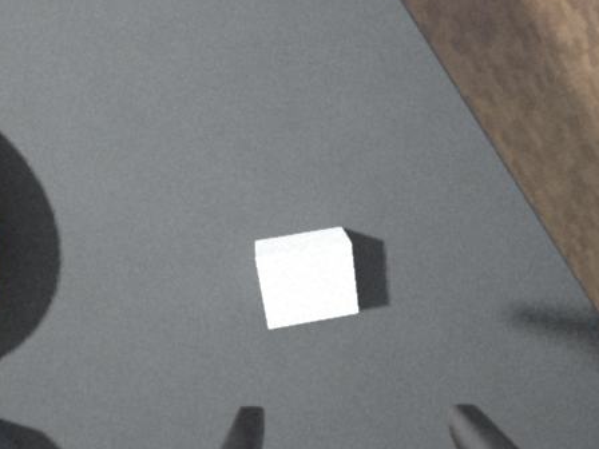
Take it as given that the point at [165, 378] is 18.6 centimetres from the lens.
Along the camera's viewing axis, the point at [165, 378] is 18.6 centimetres out.
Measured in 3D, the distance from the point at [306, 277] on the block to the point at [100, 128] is 8.7 centimetres.
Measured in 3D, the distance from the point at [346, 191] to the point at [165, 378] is 10.7 centimetres.
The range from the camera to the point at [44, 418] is 18.6 centimetres.
